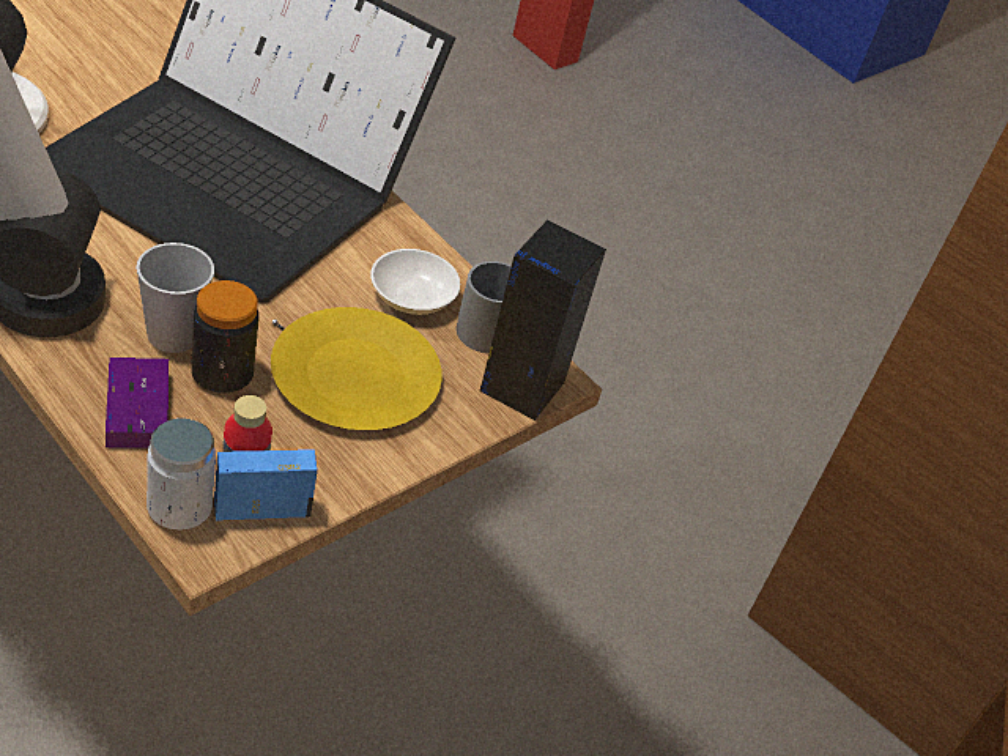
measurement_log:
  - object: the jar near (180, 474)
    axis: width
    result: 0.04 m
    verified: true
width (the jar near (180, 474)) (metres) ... 0.04
